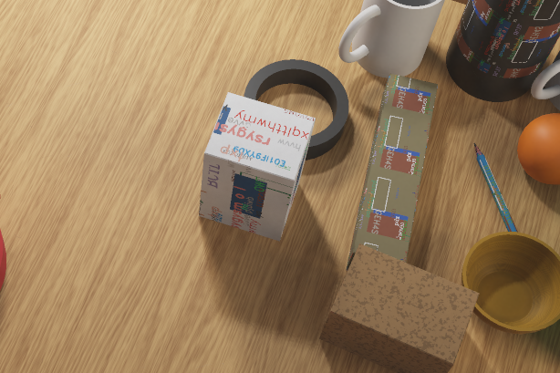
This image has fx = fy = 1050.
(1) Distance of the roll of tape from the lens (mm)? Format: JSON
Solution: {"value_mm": 1001}
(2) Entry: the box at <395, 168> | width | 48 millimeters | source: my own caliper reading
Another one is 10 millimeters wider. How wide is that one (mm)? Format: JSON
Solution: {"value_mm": 58}
